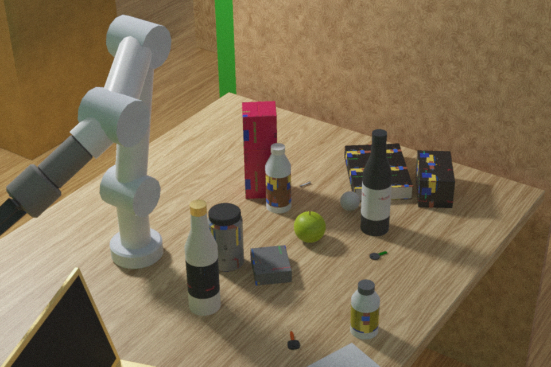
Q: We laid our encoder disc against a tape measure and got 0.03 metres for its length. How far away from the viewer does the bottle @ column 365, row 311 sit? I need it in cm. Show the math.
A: True span ≈ 11.3 cm
Opposite edges: (364, 339), (366, 279)
Span in pixels = √((366 − 364)² + (339 − 279)²) = 60 px
Focal length ≈ 960 px
Distance from the camera = focal length × true span / span in pixels = 960 × 11.3 / 60 = 180.8 cm
